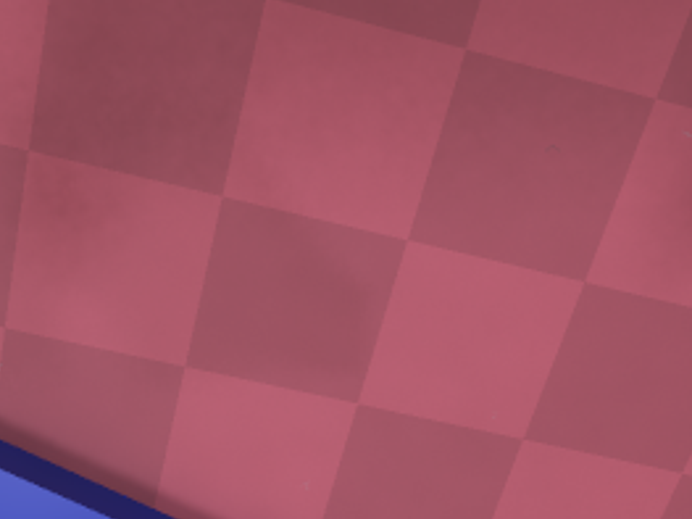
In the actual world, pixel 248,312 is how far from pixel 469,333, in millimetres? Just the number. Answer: 41
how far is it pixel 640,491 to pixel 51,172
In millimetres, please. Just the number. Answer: 129
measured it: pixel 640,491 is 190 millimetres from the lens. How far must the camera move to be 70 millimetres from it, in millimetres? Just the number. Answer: 120
